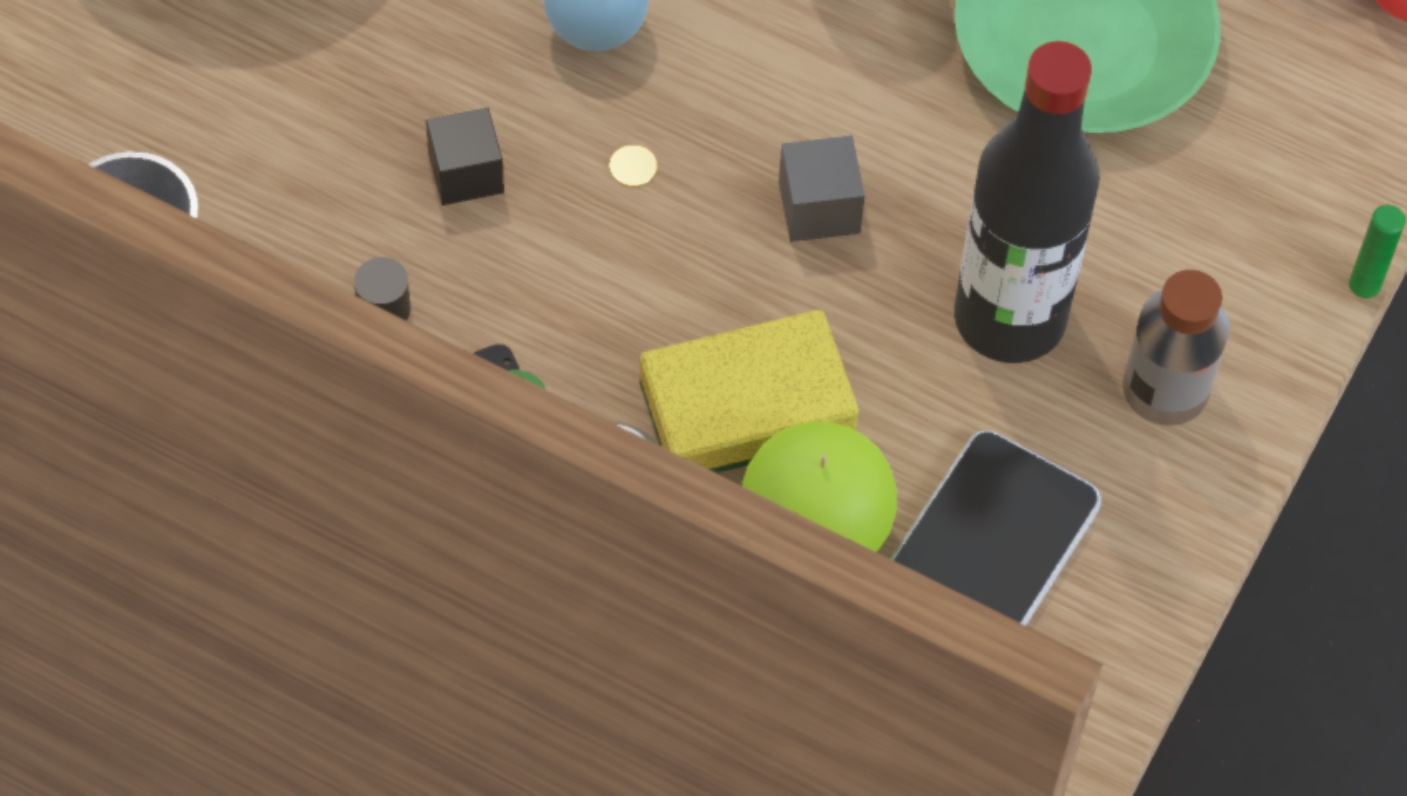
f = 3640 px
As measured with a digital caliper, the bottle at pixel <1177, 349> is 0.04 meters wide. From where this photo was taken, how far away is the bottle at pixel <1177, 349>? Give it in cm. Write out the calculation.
Actual size = 4.0 cm (from the question)
Edge pixels: (1134, 335), (1220, 358)
Size in the image = √((1220 - 1134)² + (358 - 335)²) = 89 px
Depth = focal length · actual size / size in the image = 3640 · 4.0 / 89 = 163.6 cm
